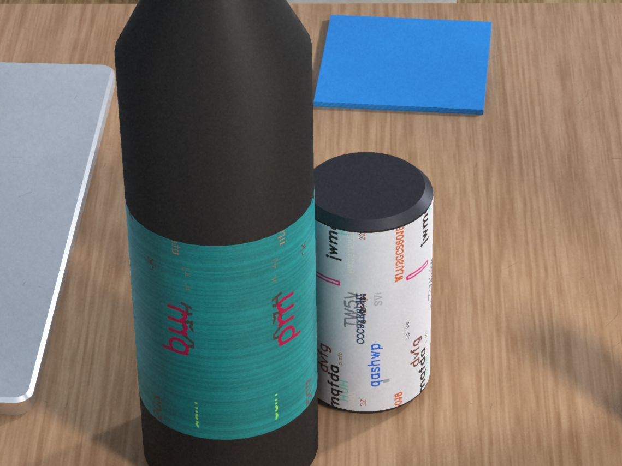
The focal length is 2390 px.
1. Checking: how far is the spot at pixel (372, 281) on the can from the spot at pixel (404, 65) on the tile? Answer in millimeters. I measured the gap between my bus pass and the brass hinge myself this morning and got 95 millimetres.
343 millimetres.
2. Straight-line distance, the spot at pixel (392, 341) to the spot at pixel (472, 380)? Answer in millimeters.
70 millimetres.
